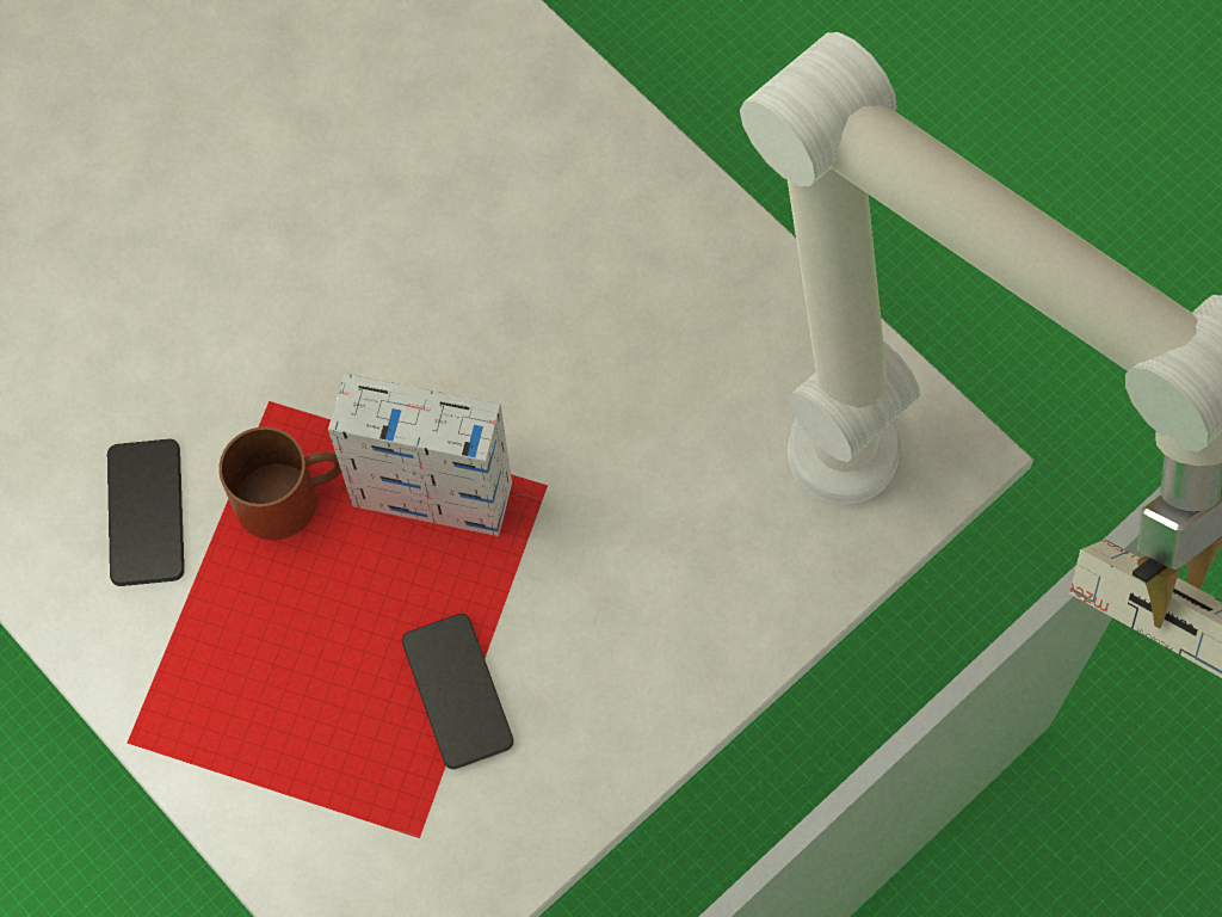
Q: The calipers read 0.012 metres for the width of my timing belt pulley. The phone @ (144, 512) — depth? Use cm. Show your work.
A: Physical size ≈ 7.6 cm
Opposite edges: (109, 514), (181, 511)
Apparent size = √((181 − 109)² + (514 − 511)²) = 72 px
Focal length ≈ 2380 px
Depth = focal length × physical size / apparent size = 2380 × 7.6 / 72 = 251.2 cm
